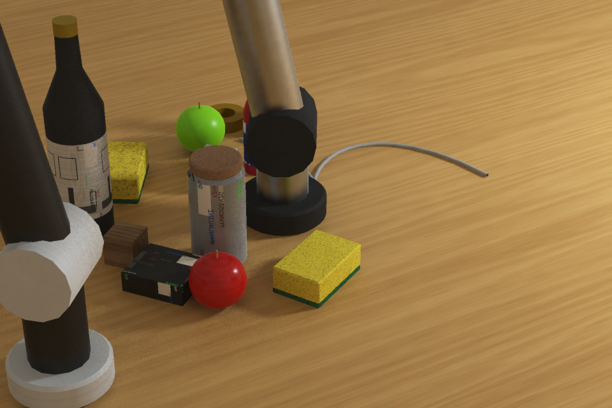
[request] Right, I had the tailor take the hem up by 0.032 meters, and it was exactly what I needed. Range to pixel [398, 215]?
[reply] Roughly 1.71 meters.
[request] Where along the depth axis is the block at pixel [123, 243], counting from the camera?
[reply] Roughly 1.57 meters.
